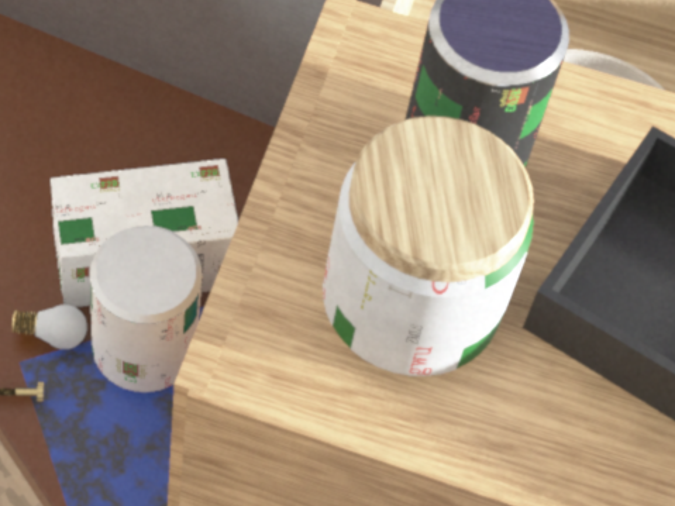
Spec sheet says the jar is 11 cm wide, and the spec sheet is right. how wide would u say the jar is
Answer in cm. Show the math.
True span: about 11.0 cm (as stated)
No estimate is needed, so the answer is 11.0 cm.
